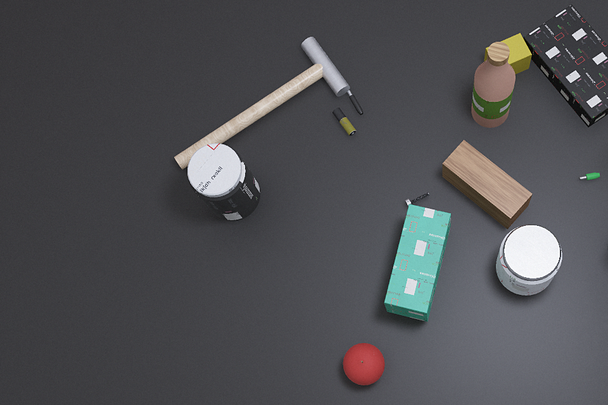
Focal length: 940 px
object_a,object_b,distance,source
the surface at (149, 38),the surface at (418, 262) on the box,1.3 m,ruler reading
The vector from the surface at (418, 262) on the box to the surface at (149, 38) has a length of 1.3 m.
